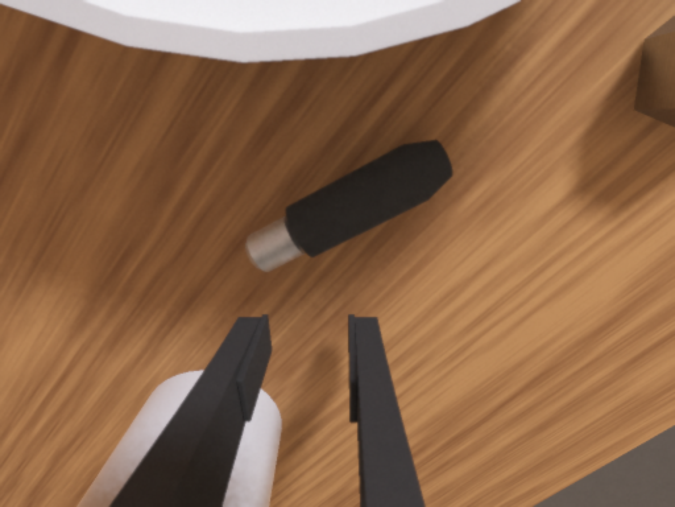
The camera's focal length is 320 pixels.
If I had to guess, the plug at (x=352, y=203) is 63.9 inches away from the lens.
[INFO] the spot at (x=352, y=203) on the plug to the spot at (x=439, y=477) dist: 4.9 inches
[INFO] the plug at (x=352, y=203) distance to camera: 2.8 inches
